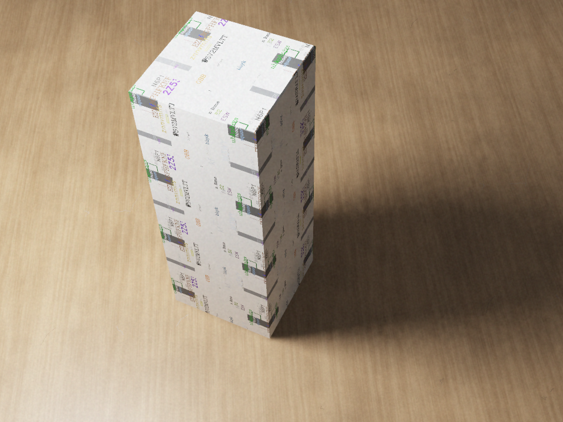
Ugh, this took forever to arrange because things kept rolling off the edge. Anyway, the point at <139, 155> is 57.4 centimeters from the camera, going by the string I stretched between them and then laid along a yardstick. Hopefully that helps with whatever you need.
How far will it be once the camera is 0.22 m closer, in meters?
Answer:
0.354
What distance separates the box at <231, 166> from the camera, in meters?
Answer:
0.37
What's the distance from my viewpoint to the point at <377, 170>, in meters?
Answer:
0.56
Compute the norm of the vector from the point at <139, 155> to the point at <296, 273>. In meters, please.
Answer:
0.159
